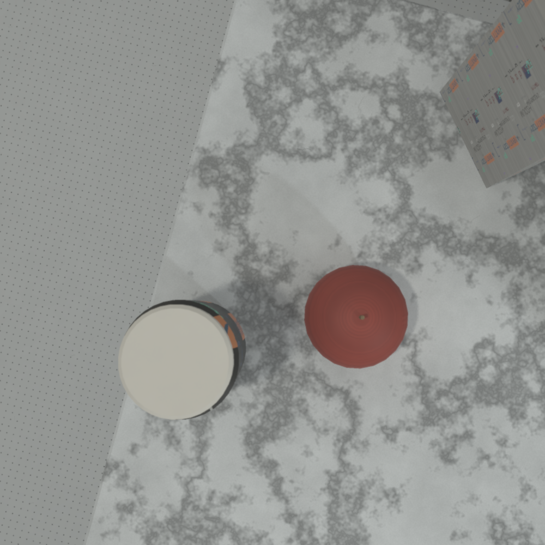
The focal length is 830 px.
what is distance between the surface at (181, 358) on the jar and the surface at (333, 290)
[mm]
~130 mm
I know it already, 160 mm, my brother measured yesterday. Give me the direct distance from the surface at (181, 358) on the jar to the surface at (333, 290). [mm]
No need to estimate: it's 160 mm.
